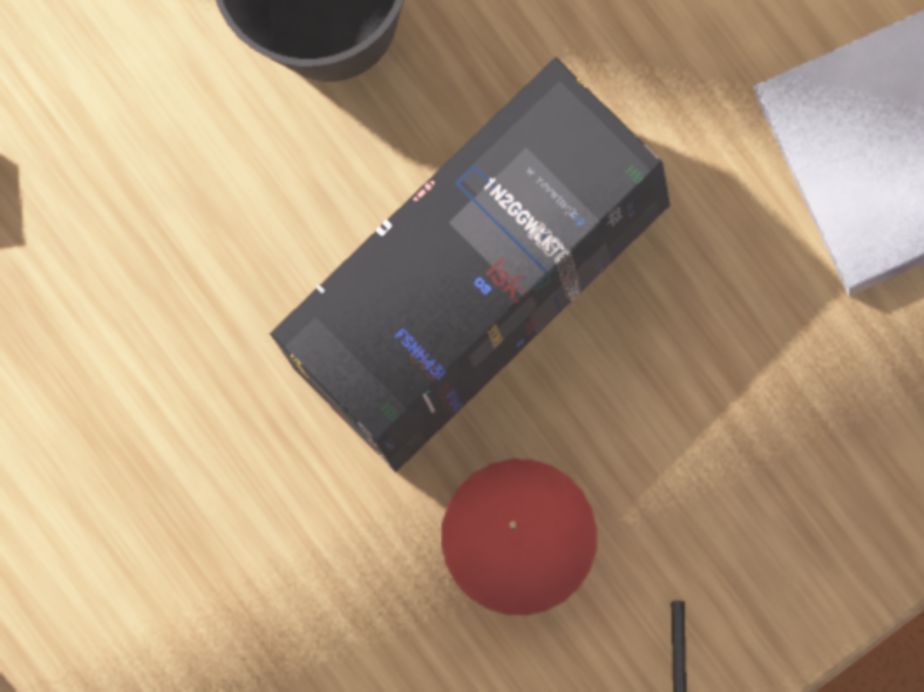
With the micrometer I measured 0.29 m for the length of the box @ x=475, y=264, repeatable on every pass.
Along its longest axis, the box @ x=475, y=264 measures 0.29 m.
